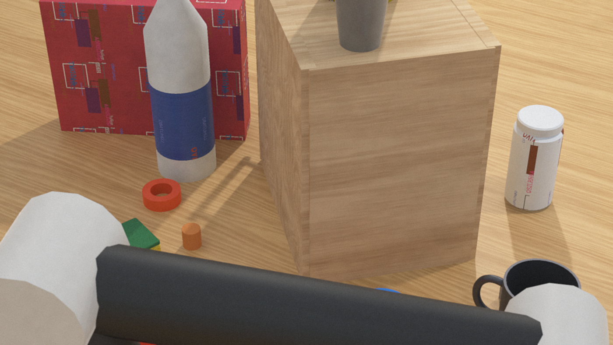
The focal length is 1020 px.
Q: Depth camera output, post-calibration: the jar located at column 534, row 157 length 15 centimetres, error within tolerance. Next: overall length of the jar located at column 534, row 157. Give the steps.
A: Actual span ≈ 15.0 cm (your figure)
So the length is 15.0 cm.
